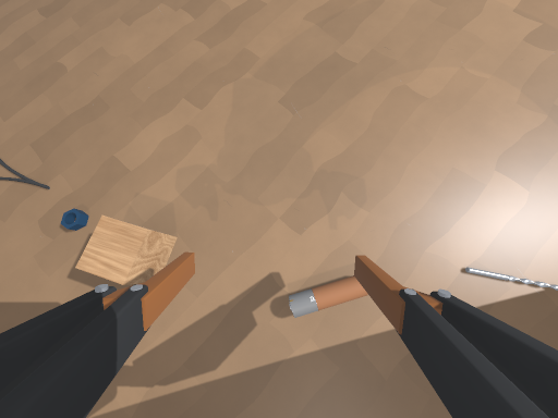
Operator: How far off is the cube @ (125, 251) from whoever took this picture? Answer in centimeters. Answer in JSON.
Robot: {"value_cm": 17.4}
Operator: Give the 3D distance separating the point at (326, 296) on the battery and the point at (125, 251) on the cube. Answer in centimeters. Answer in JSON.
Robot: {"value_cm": 16.7}
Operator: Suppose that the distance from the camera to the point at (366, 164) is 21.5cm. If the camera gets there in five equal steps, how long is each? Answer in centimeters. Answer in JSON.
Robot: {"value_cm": 4.3}
